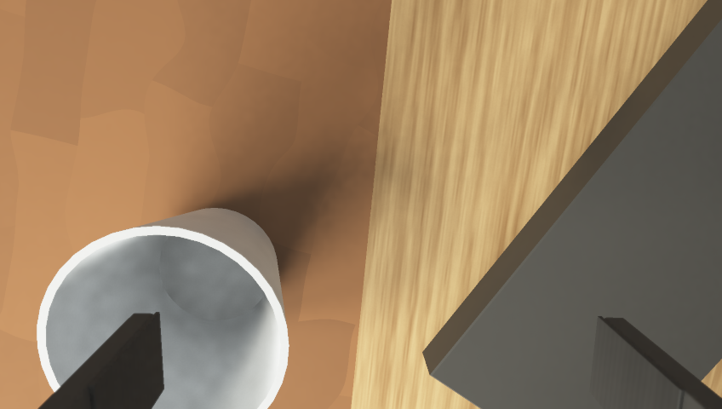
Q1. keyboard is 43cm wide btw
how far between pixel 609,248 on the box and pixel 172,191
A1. 21.4cm

